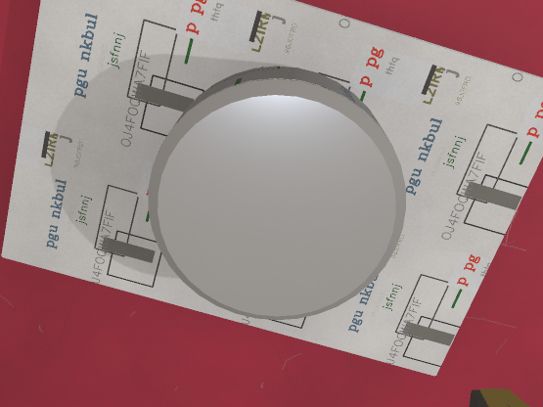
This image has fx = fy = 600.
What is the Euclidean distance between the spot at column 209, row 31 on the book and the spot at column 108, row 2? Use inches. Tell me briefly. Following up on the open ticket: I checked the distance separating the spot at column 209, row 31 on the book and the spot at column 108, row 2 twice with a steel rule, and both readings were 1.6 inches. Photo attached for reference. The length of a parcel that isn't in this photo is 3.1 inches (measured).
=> 1.6 inches, going by the figure you gave.
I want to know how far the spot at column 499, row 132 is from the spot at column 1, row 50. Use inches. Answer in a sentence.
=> It comes to 8.2 inches.
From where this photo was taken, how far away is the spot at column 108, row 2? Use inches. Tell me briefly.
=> Depth: 9 inches.
